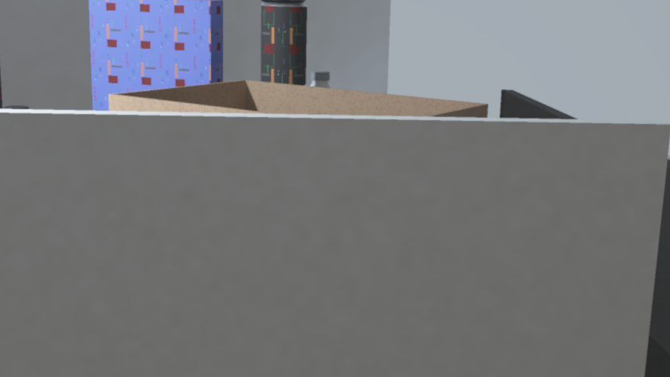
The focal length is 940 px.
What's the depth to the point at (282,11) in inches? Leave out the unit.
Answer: 52.8
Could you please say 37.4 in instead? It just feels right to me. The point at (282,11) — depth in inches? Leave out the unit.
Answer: 52.8
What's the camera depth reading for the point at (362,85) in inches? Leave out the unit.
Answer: 265.2
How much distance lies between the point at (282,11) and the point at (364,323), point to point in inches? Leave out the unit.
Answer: 26.1
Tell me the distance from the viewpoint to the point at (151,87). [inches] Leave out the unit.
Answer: 55.7
